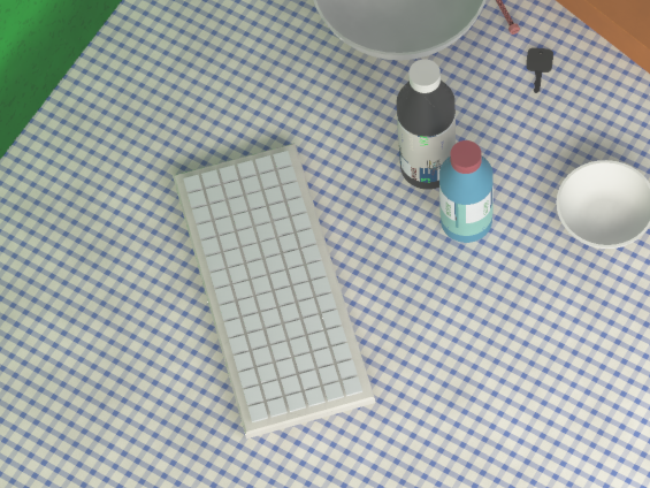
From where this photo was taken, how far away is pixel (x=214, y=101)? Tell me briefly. Pixel (x=214, y=101) is at a depth of 2.3 m.
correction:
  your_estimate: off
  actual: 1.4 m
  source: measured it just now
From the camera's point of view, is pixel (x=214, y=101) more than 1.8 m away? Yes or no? No.
